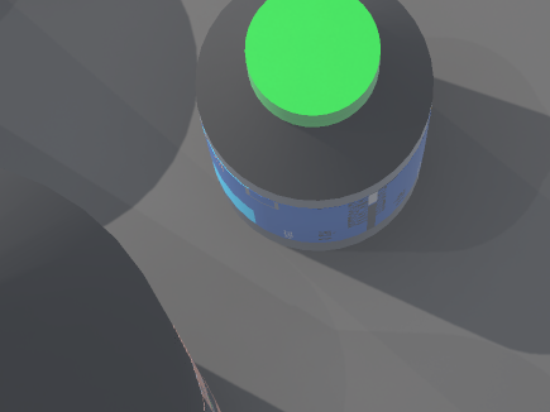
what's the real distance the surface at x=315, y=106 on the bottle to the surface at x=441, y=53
12.6 centimetres.
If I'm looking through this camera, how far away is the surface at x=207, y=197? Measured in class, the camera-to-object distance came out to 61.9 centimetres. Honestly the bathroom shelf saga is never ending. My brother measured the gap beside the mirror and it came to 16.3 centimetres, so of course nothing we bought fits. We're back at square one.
61.9 centimetres.
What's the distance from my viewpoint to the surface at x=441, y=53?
62.3 centimetres.
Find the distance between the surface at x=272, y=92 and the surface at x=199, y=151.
11 centimetres.
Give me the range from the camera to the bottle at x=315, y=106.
51.2 centimetres.
